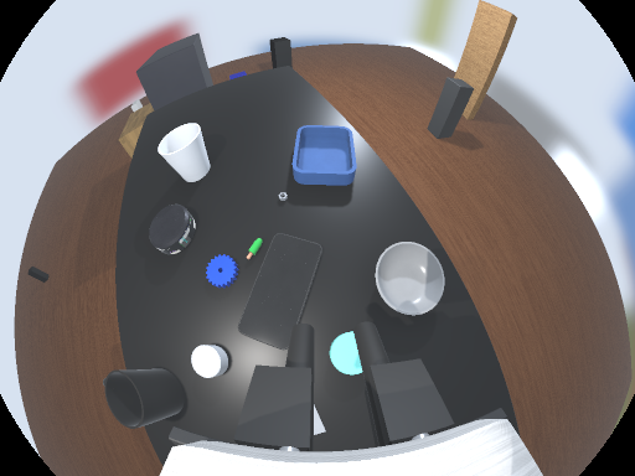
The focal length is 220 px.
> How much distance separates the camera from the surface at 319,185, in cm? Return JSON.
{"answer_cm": 38}
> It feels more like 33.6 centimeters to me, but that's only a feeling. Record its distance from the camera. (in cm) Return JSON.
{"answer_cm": 38}
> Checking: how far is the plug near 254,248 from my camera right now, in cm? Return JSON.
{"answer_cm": 31.4}
